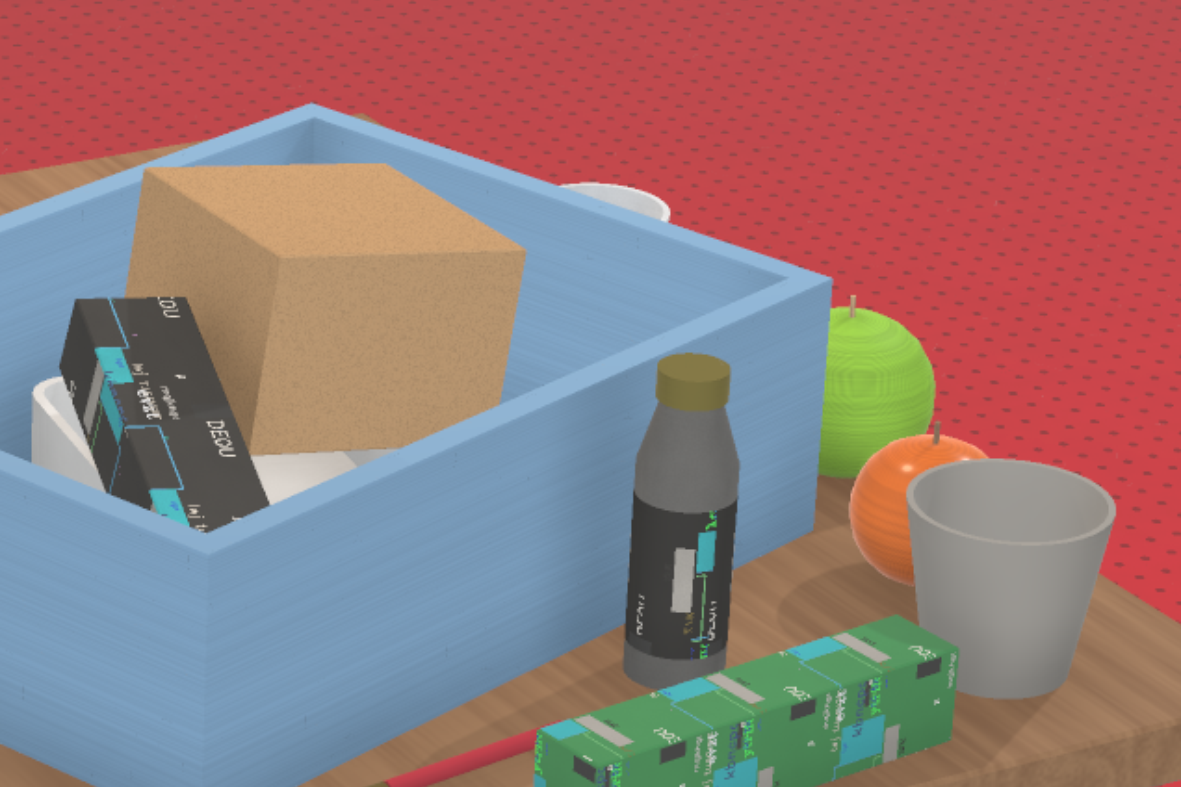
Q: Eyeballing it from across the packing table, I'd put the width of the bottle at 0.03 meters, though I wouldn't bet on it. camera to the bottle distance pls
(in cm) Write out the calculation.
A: Real size ≈ 4.2 cm
Edges: (631, 518), (733, 525)
Size in the image = sqrt((733 - 631)^2 + (525 - 518)^2) = 102 px
Focal length ≈ 5380 px
Depth = focal length * real size / size in the image = 5380 * 4.2 / 102 = 221.5 cm
